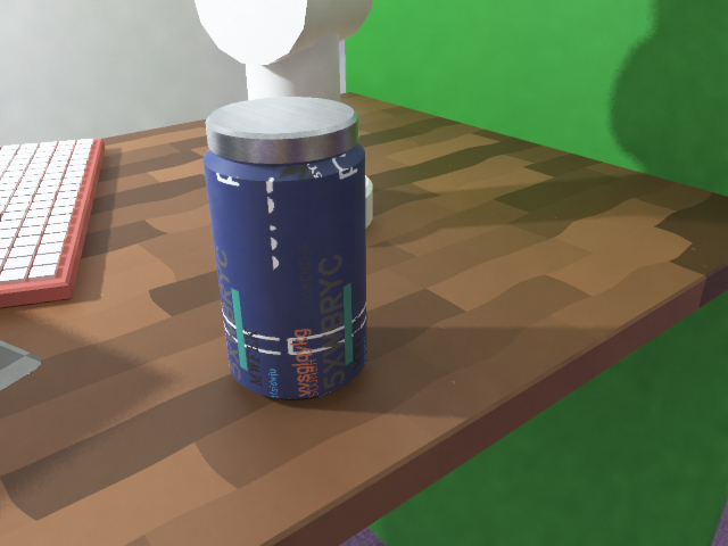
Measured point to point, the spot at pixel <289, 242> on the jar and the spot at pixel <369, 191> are 247 mm apart.
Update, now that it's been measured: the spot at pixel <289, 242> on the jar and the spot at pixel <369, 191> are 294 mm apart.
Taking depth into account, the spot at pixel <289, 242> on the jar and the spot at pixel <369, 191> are 294 mm apart.
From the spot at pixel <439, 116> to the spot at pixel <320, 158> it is 731 mm.
